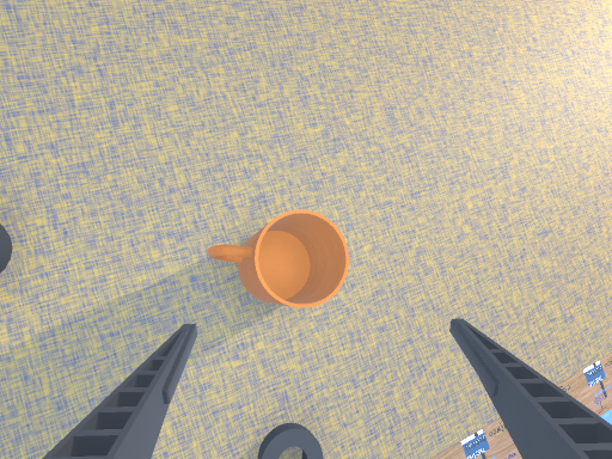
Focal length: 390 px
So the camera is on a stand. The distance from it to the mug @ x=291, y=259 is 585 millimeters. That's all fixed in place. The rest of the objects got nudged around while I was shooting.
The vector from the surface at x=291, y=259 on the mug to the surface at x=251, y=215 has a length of 89 millimeters.
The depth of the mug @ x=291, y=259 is 585 millimeters.
